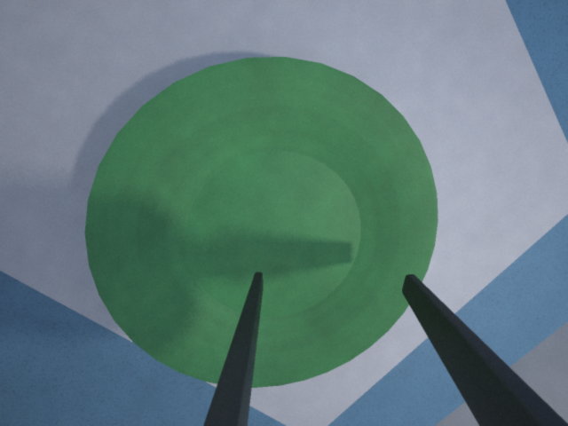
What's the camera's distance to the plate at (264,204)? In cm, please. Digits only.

16.3

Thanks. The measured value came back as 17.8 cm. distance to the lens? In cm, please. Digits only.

17.8

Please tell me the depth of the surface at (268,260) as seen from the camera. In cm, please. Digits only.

19.1

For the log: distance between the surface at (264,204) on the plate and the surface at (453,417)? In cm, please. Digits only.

59.6

